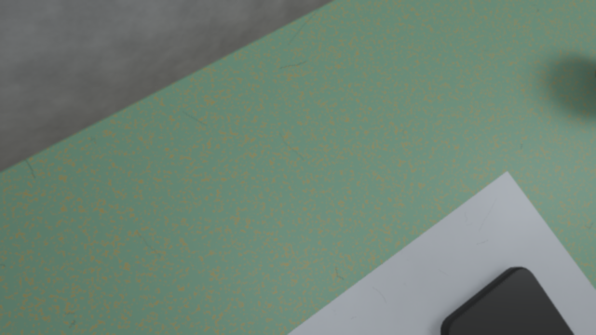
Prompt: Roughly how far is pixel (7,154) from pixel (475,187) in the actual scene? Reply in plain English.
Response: They're about 0.628m apart.

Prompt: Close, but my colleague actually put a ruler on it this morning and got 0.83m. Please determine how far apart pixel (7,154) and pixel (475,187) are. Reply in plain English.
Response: You said it's 0.83m.

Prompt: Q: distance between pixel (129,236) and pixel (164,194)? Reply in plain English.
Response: 0.038m

